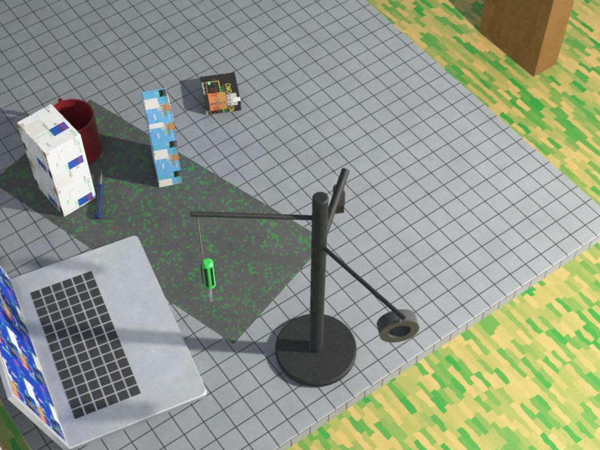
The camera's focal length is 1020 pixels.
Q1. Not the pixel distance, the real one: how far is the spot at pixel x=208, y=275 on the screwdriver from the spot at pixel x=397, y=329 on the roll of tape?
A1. 0.28 m

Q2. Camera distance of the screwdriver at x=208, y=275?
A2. 1.47 m

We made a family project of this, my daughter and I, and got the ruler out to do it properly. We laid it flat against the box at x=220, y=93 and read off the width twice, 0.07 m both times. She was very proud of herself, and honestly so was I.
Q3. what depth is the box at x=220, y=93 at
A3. 2.05 m

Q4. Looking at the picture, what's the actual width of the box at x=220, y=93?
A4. 0.07 m

